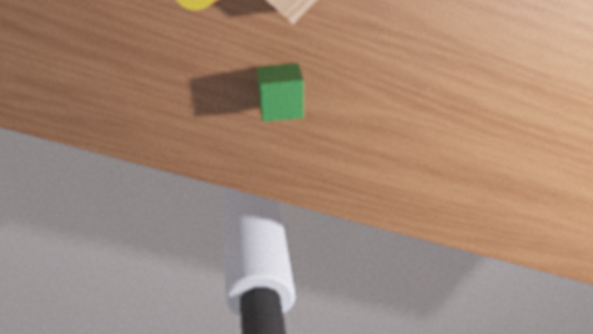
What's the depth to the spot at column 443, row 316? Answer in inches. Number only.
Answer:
88.4
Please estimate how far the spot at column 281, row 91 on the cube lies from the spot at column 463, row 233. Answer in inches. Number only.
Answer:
12.8
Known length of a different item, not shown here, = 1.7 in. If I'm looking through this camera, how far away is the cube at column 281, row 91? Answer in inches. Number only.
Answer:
19.8
